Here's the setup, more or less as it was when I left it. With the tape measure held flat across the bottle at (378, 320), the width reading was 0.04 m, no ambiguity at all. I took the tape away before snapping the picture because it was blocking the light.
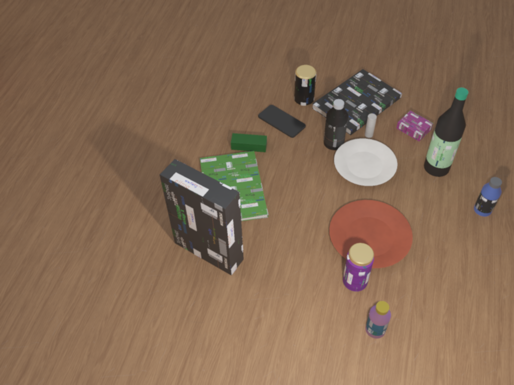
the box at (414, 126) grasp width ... 0.08 m
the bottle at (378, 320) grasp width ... 0.04 m
